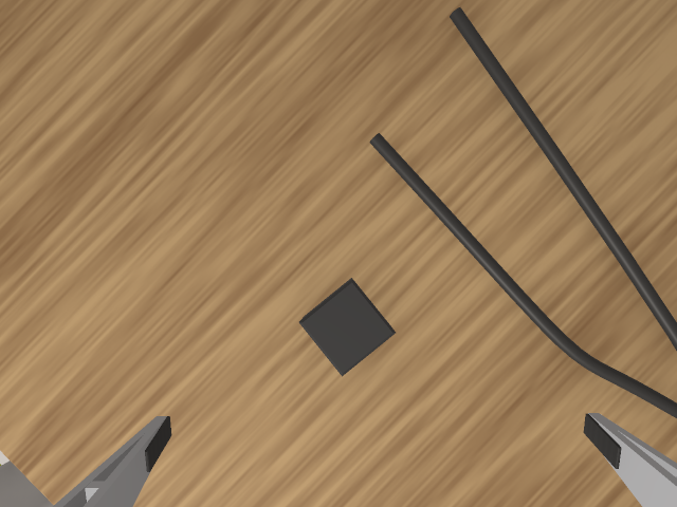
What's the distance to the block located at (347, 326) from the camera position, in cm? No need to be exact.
around 20 centimeters
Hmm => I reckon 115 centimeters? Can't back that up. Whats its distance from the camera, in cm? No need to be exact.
around 20 centimeters
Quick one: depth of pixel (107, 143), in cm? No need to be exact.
around 24 centimeters
